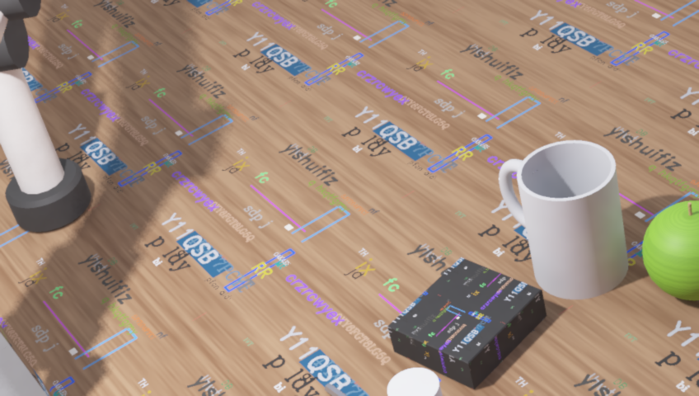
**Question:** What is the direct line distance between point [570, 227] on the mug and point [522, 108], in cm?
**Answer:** 26.9

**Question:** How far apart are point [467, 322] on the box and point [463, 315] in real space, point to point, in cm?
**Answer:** 0.8

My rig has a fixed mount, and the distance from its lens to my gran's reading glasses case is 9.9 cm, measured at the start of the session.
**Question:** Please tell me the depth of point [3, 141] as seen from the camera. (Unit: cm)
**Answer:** 125.8

